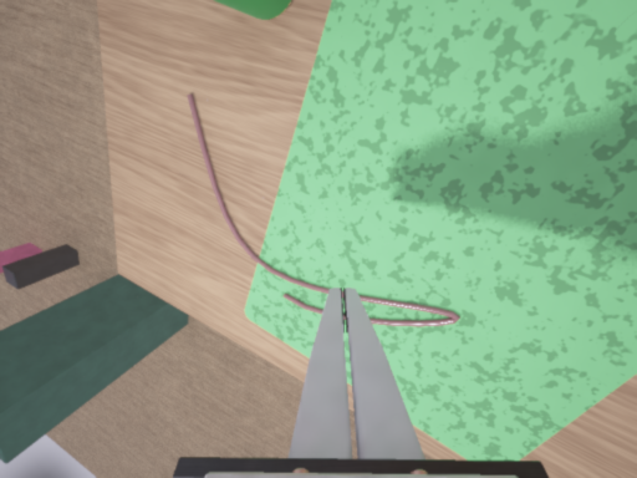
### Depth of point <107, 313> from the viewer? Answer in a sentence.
Its depth is about 140.3cm.

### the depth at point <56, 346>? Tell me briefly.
About 121.4cm from the camera.

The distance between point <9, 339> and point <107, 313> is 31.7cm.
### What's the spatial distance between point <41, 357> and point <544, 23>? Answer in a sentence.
I get 161.7cm.

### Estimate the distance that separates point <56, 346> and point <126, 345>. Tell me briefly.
Straight line: 24.3cm.

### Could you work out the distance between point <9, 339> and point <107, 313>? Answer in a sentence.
It comes to 31.7cm.

